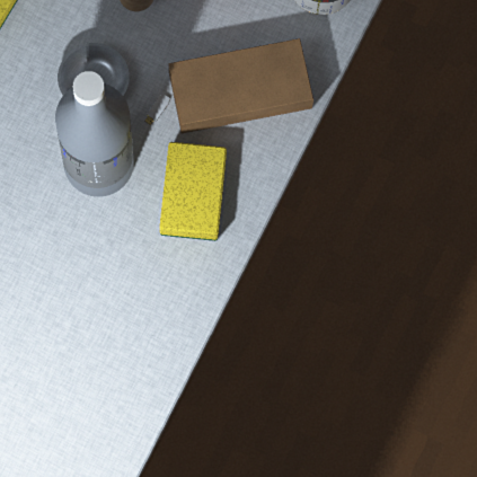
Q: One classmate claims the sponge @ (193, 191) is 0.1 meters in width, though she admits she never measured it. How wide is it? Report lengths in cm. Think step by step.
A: Depth ≈ 271.5 cm
Edges: (164, 188), (221, 194)
Size in pixels = sqrt((221 - 164)^2 + (194 - 188)^2) = 57 px
Focal length ≈ 2550 px
Actual size = depth * size in pixels / focal length = 271.5 * 57 / 2550 = 6.1 cm
